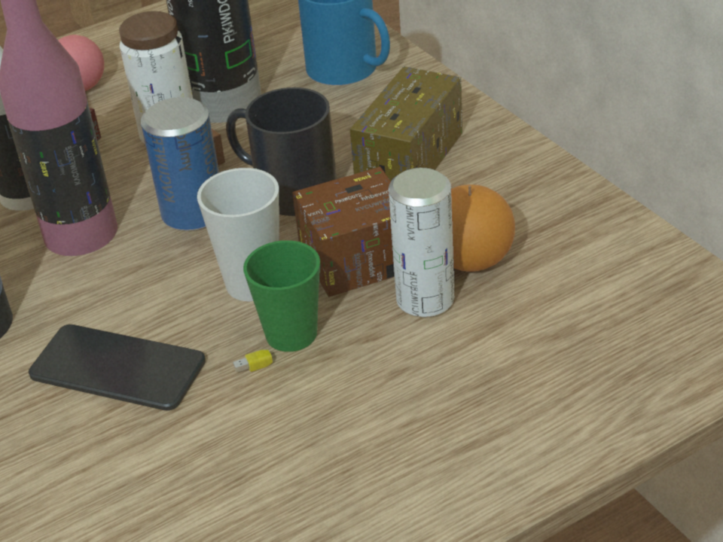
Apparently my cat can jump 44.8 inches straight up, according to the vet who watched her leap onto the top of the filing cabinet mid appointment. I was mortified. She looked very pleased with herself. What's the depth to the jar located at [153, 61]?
51.7 inches
